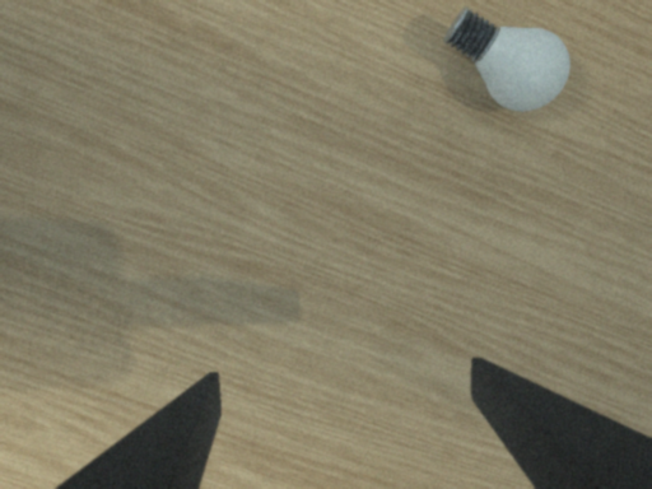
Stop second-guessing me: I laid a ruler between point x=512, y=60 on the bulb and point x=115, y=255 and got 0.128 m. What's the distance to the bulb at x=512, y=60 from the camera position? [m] 0.133 m
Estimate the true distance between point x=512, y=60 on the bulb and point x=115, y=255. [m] 0.128 m
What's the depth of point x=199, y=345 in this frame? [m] 0.154 m
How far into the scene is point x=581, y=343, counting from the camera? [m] 0.165 m
